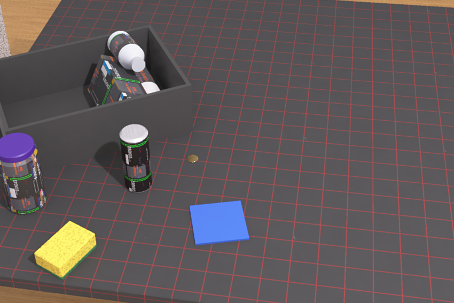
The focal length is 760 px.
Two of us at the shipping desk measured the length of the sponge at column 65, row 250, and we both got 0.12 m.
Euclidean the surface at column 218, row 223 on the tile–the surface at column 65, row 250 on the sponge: 0.34 m
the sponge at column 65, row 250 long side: 0.12 m
